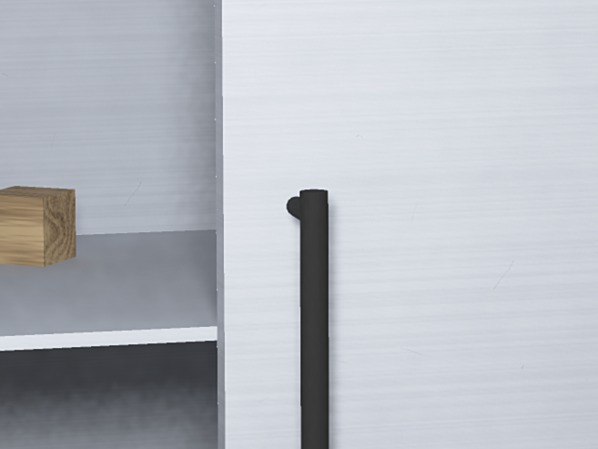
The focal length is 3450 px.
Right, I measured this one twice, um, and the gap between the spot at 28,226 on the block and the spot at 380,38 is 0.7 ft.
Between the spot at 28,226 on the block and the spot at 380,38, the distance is 0.7 ft.
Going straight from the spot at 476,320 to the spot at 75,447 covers 0.9 ft.
